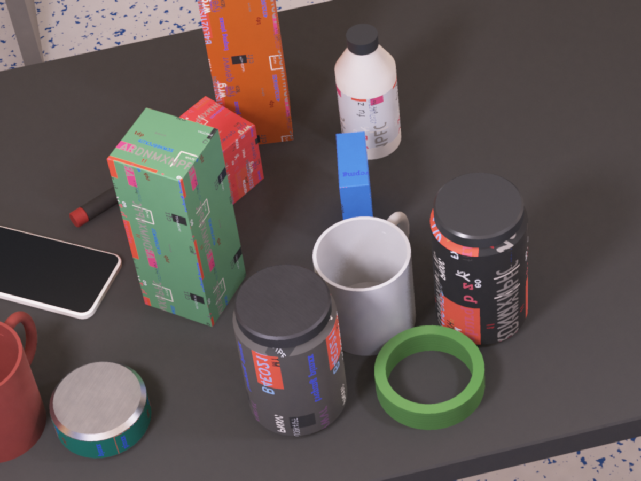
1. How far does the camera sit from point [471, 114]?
Looks like 1.71 metres.
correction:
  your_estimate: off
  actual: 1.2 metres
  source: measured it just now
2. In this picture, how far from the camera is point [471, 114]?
That's 1.2 metres.
